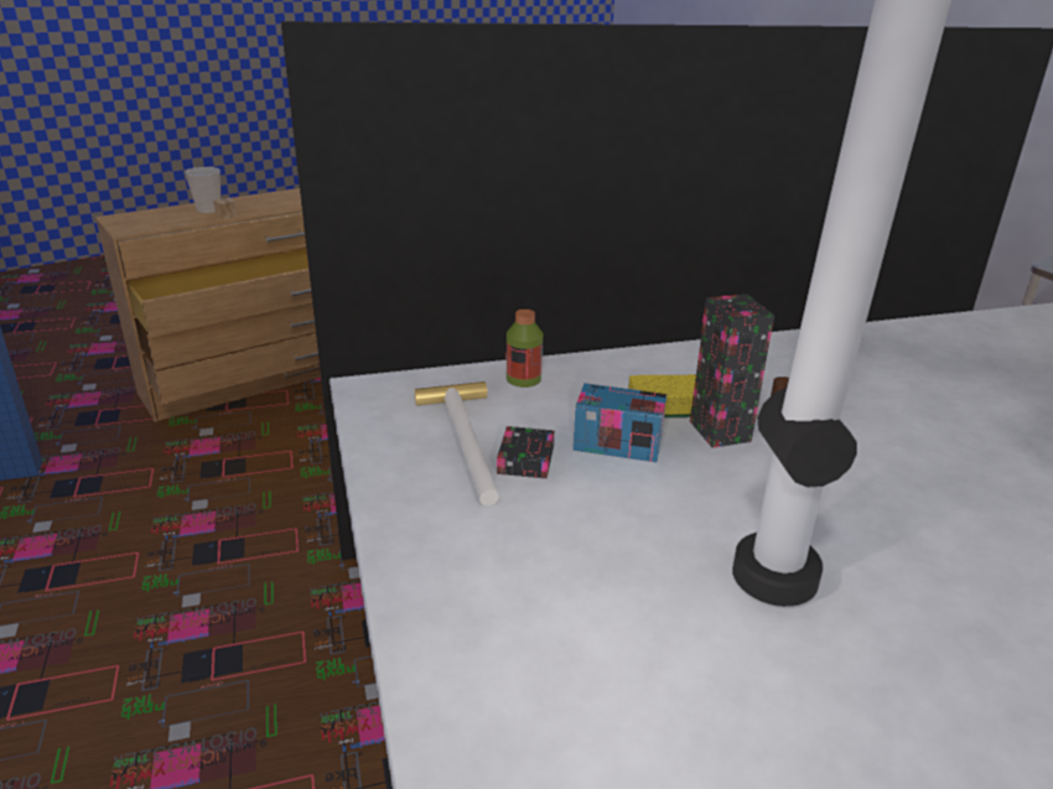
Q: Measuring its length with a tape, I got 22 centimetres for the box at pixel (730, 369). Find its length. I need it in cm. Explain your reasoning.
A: Actual span ≈ 22.0 cm (your figure)
Answer: 22.0 cm
